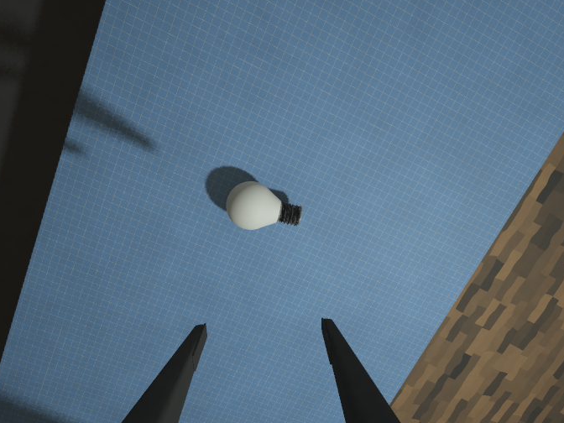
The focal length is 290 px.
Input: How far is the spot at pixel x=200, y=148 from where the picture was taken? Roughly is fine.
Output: about 34 centimetres
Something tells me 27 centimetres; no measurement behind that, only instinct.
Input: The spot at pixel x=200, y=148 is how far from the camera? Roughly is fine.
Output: about 34 centimetres
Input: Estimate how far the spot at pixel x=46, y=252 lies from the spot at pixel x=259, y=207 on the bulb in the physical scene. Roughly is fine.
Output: about 28 centimetres
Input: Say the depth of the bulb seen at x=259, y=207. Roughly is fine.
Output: about 31 centimetres
